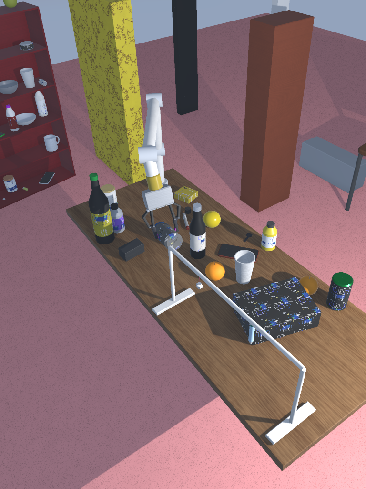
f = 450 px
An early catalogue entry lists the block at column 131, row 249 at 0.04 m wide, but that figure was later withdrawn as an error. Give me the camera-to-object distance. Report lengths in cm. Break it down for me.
Actual size ≈ 5.9 cm
Endpoints: (128, 242), (135, 256)
Size in the image = √((135 - 128)² + (256 - 242)²) = 16 px
Depth = focal length × actual size / size in the image = 450 × 5.9 / 16 = 165.9 cm
